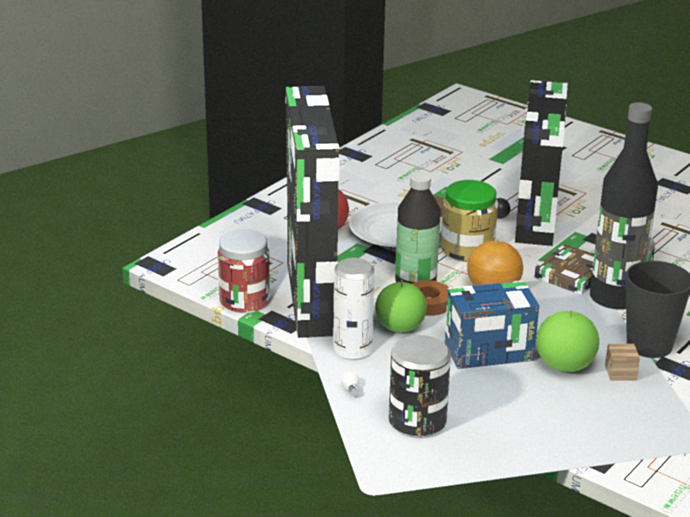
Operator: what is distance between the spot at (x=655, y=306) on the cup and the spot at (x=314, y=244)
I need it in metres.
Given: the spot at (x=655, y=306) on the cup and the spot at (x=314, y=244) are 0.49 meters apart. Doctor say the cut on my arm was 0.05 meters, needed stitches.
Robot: 0.49 m
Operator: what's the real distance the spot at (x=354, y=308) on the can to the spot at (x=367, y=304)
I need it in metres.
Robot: about 0.02 m
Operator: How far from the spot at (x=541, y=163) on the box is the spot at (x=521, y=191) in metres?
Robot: about 0.06 m
